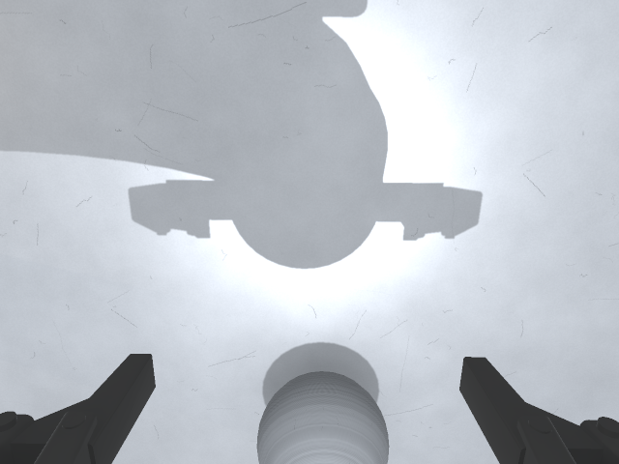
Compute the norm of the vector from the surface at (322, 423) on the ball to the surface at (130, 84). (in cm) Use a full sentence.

The Euclidean distance from the surface at (322, 423) on the ball to the surface at (130, 84) measures 17.6 cm.

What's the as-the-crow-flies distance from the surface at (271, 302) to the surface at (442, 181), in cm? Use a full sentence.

The segment joining the surface at (271, 302) and the surface at (442, 181) has a length of 10.8 cm.

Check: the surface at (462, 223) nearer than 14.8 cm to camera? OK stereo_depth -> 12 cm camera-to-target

Yes.

